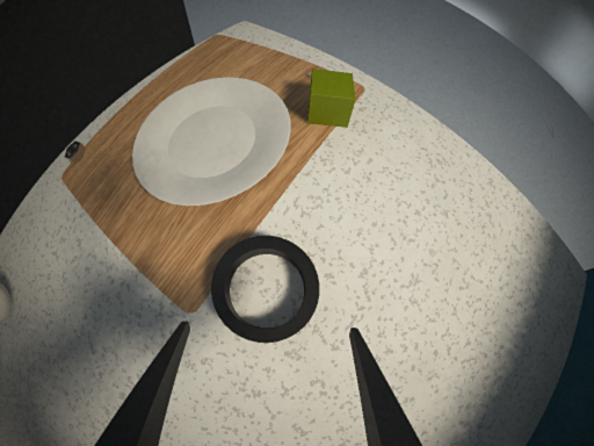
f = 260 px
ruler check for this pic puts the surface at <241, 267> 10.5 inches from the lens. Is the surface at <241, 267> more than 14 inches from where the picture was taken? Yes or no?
no
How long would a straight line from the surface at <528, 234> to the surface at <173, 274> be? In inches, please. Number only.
19.3
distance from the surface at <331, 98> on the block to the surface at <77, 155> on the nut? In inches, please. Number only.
15.2
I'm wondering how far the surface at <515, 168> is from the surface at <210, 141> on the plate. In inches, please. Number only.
77.7
